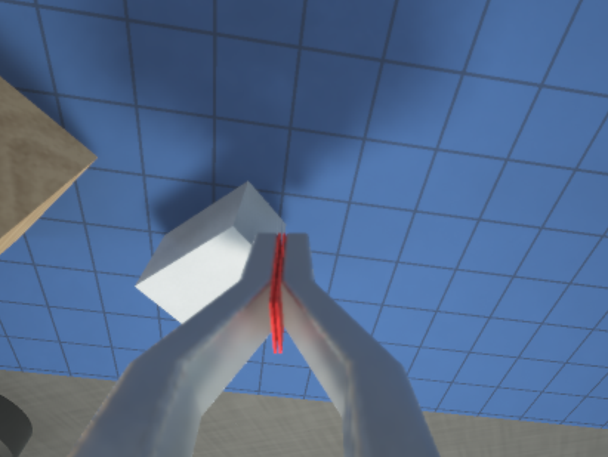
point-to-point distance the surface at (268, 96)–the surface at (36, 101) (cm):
8
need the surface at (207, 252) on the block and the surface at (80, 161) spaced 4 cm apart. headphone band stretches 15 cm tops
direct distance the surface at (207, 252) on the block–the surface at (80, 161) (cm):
6
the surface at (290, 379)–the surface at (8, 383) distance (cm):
17
